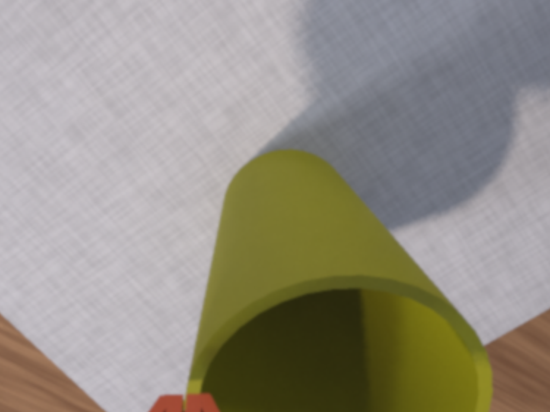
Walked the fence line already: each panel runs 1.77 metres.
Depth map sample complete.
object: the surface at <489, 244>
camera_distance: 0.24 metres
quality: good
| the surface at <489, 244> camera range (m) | 0.24 |
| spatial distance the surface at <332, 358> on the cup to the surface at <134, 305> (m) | 0.089 |
